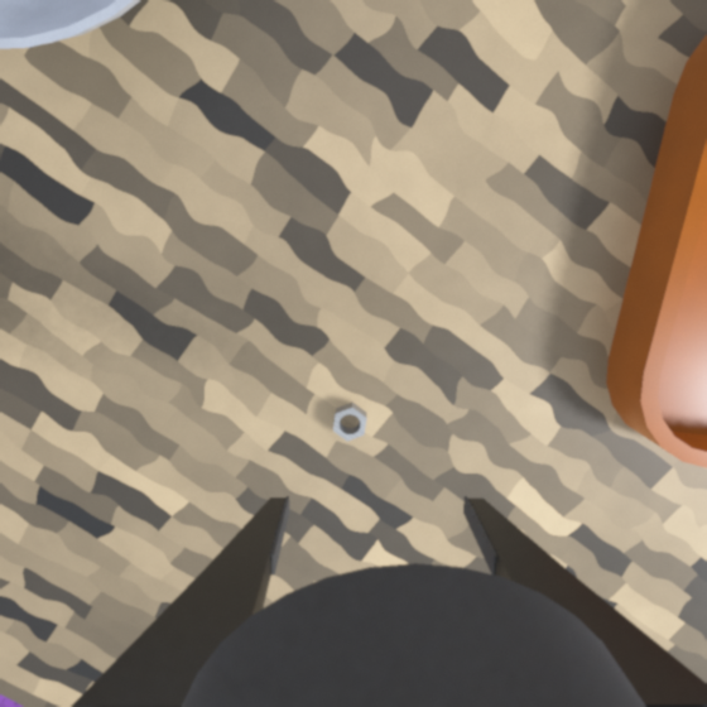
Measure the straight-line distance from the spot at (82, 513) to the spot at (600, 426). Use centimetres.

28.5

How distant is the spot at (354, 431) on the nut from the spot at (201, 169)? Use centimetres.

14.5

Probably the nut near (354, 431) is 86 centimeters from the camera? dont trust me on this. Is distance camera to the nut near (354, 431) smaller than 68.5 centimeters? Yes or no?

yes

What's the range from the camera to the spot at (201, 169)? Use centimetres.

20.6

